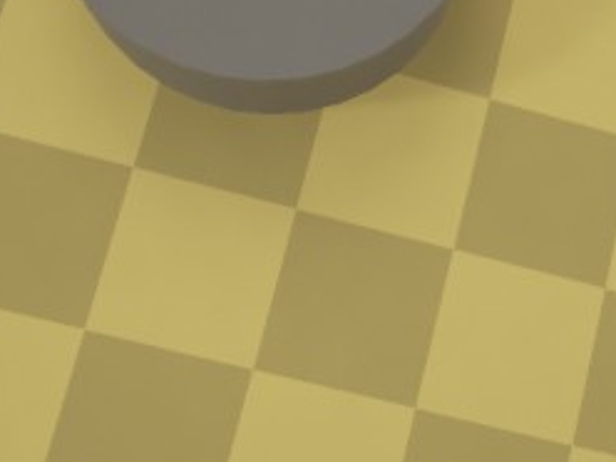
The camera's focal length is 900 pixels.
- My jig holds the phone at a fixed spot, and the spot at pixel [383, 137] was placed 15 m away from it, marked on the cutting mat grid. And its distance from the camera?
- That 15 m doesn't fit this picture. I'd estimate 14.9 centimeters.
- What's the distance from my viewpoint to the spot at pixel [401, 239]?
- around 14.7 centimeters
